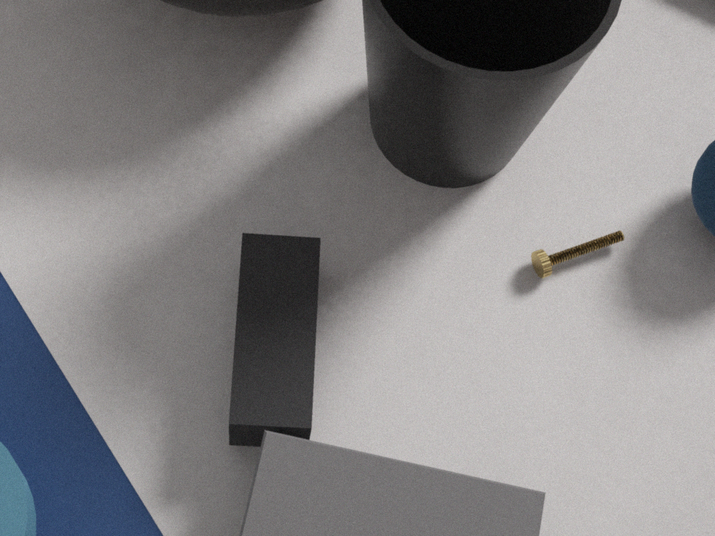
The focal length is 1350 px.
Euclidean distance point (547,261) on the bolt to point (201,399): 12 centimetres
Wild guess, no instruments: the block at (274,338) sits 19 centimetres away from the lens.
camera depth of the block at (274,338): 42 centimetres
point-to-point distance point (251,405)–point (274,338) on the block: 2 centimetres
